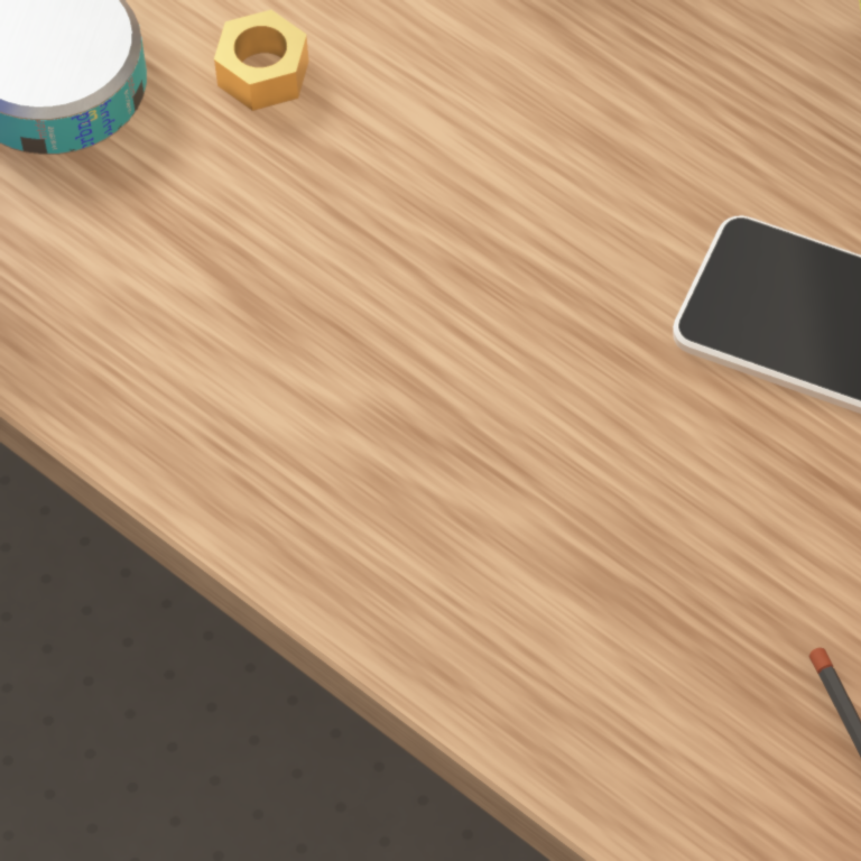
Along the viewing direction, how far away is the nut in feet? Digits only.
4.9
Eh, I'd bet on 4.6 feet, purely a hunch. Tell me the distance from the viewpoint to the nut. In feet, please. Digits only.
4.9
